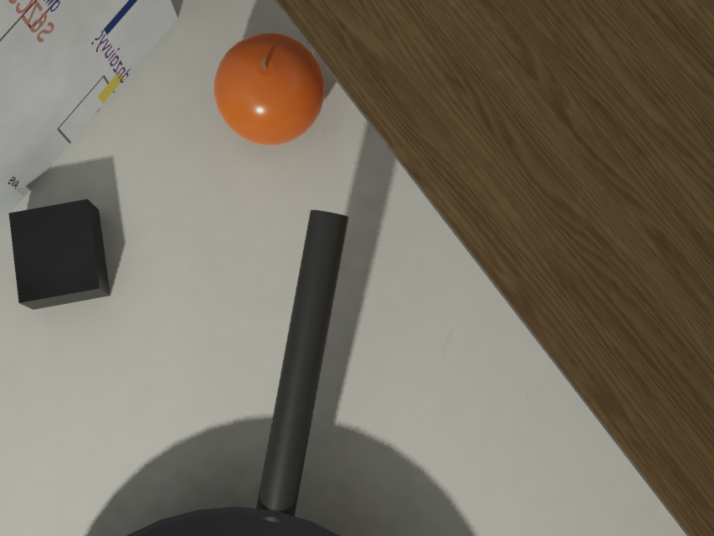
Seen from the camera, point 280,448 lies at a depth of 48cm.
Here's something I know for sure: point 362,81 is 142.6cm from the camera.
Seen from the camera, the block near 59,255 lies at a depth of 52.7cm.
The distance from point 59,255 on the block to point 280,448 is 18.1cm.
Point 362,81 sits 142.6cm from the camera.
